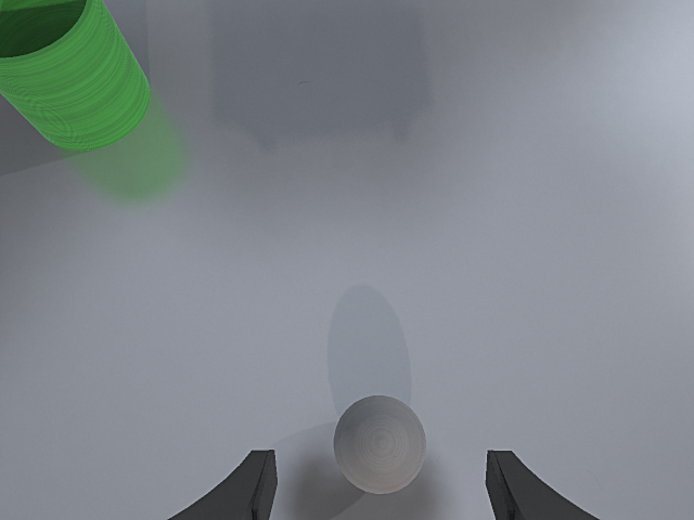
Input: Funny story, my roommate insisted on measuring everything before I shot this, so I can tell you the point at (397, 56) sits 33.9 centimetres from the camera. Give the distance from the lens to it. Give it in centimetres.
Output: 33.9
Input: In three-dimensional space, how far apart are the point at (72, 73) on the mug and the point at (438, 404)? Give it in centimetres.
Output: 25.7
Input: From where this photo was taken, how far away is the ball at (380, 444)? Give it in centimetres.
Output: 21.4
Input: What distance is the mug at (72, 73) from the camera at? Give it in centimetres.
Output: 26.3
